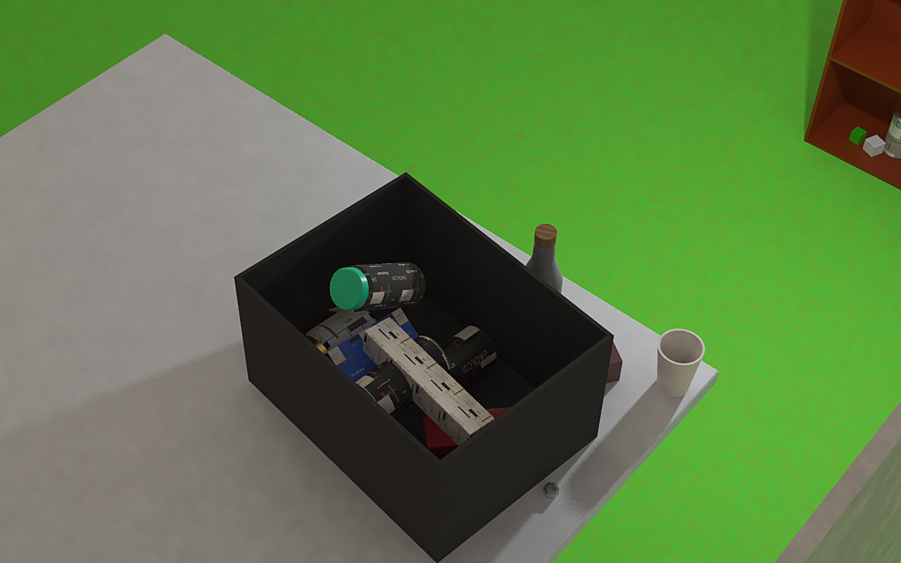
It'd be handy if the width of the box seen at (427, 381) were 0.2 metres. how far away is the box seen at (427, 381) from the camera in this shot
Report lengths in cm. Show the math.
True span ≈ 4.8 cm
Edges: (412, 392), (439, 365)
Span in pixels = √((439 − 412)² + (392 − 365)²) = 38 px
Focal length ≈ 1410 px
Distance = focal length × true span / span in pixels = 1410 × 4.8 / 38 = 178.1 cm
